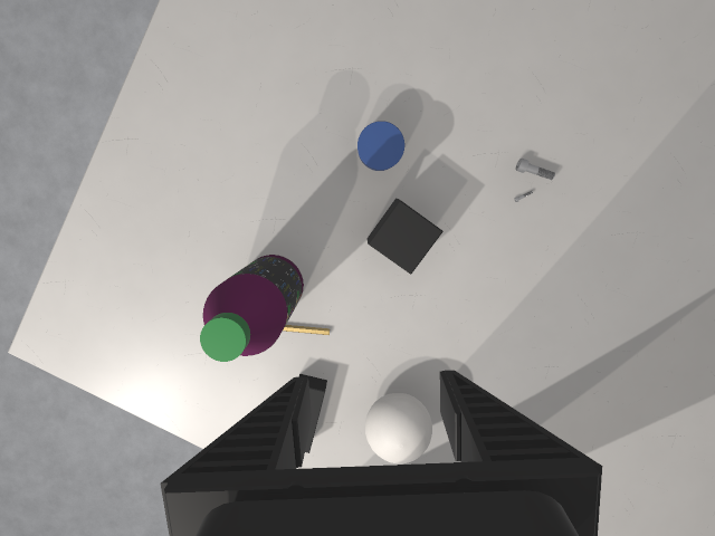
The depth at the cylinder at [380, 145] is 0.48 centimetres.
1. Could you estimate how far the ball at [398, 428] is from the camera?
42.6 centimetres
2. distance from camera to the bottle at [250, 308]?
32.5 centimetres
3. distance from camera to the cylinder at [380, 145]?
I think there's been a mix-up: it looks like 40.8 centimetres, not 0.48 centimetres.
